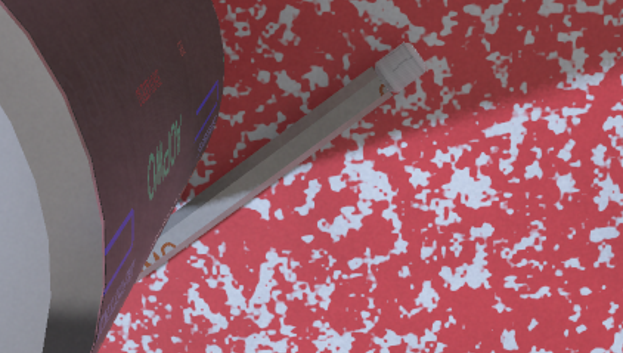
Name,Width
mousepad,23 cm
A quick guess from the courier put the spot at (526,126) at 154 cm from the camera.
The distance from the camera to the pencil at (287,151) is 20 cm.
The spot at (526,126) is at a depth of 20 cm.
